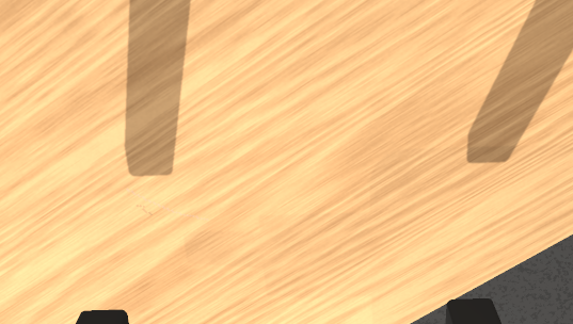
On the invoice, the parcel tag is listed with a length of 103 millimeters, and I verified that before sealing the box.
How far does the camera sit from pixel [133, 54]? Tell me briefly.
The depth of pixel [133, 54] is 159 millimeters.
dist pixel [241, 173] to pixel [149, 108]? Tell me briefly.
The vector from pixel [241, 173] to pixel [149, 108] has a length of 27 millimeters.
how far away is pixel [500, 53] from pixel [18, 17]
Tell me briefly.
As the crow flies, pixel [18, 17] to pixel [500, 53] is 108 millimeters.
